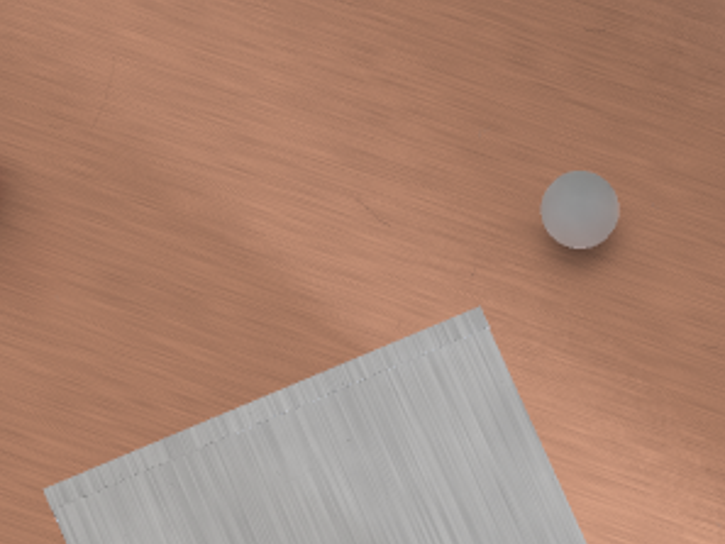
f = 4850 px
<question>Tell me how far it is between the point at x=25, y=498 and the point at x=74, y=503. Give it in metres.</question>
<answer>~0.3 m</answer>
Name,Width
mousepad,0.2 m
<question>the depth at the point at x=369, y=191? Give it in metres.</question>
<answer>Depth: 2.7 m.</answer>
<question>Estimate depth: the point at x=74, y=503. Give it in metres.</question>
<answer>About 2.36 m.</answer>
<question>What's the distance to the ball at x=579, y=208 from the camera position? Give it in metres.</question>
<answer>2.64 m, roughly.</answer>
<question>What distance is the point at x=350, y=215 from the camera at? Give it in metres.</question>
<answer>Looks like 2.69 m.</answer>
